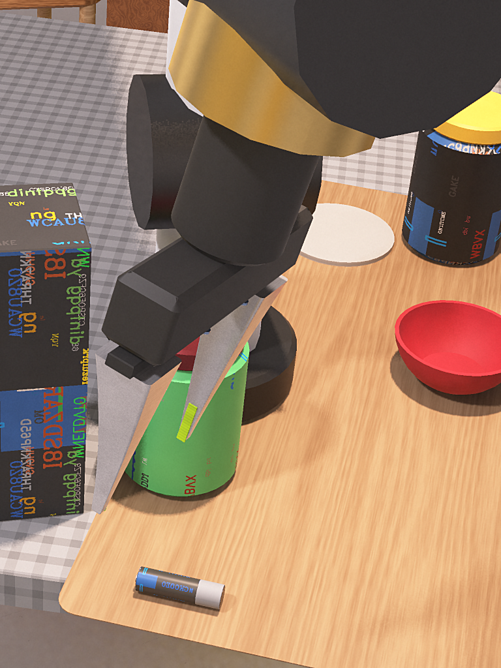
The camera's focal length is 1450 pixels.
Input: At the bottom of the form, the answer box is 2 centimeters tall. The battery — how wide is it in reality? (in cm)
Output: 1.4 centimeters
